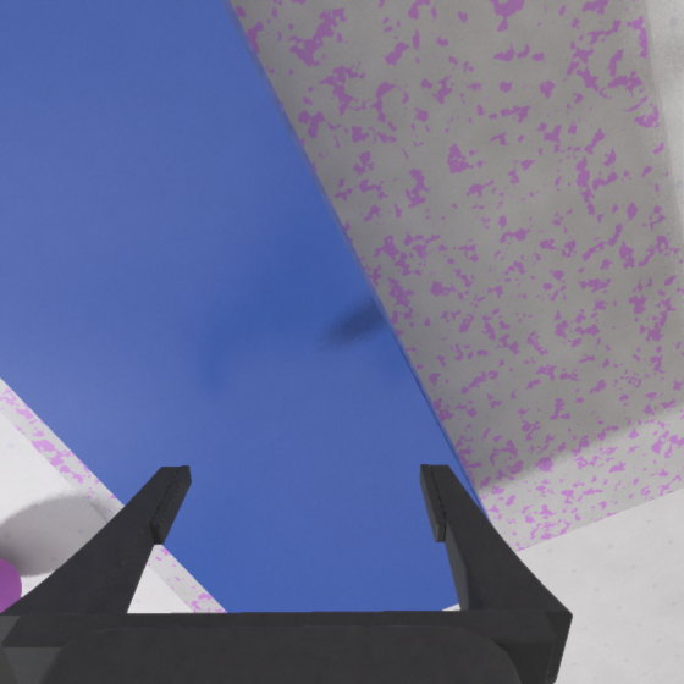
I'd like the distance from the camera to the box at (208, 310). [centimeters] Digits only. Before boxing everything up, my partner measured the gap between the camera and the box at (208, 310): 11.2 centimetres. 11.2
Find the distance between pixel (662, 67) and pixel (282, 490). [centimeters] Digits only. 17.2
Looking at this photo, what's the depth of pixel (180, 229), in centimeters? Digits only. 10.4
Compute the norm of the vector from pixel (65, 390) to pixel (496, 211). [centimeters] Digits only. 13.9
